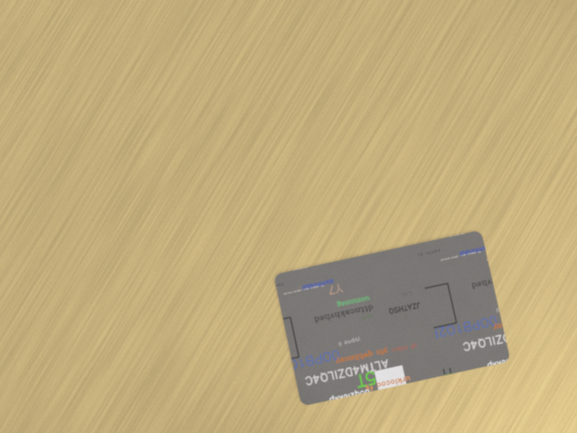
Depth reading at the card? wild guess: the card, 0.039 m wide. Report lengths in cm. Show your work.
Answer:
Actual size ≈ 5.4 cm
Endpoints: (377, 252), (406, 383)
Size in pixels = √((406 − 377)² + (383 − 252)²) = 134 px
Focal length ≈ 1240 px
Distance from the camera = focal length × actual size ÷ size in pixels = 1240 × 5.4 ÷ 134 = 50.0 cm
